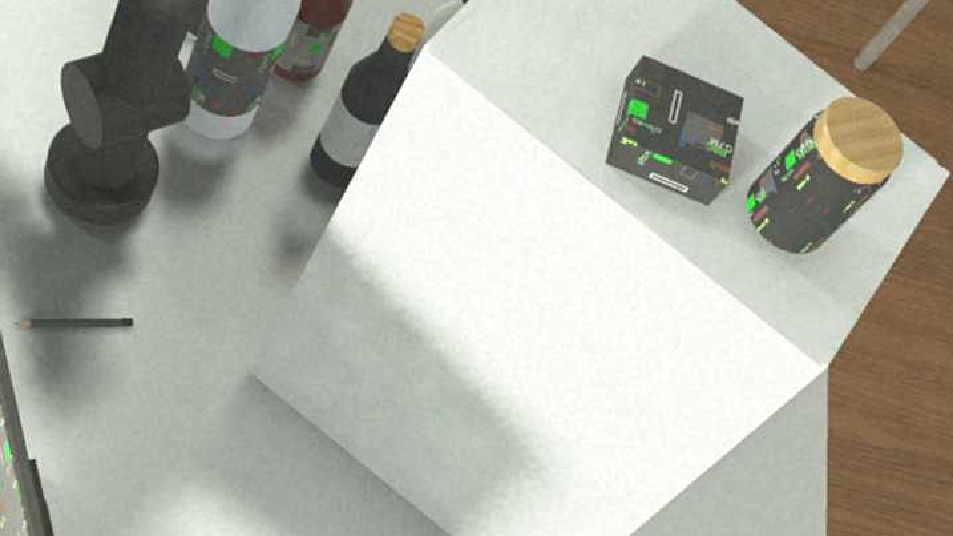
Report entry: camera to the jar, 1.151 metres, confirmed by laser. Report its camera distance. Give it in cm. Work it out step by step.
Depth = 115.1 cm (as stated)
No estimate is needed, so the answer is 115.1 cm.
